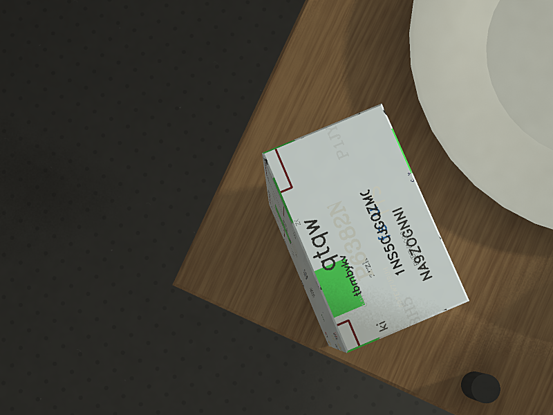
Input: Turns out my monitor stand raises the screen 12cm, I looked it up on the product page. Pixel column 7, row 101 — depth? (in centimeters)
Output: Roughly 137cm.
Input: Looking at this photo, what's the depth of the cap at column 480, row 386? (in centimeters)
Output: Roughly 51.3cm.
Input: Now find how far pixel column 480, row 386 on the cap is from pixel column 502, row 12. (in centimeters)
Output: Roughly 22.8cm.
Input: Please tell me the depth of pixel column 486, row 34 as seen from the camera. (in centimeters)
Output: Roughly 56.7cm.
